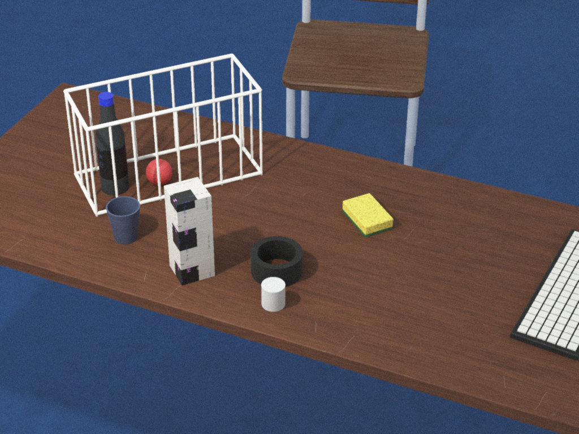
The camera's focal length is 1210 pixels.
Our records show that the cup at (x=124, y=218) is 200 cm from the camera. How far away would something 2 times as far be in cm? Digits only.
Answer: 400
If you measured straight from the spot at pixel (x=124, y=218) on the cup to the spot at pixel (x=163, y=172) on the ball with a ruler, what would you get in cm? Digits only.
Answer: 18
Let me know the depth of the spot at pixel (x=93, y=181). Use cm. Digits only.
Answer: 206
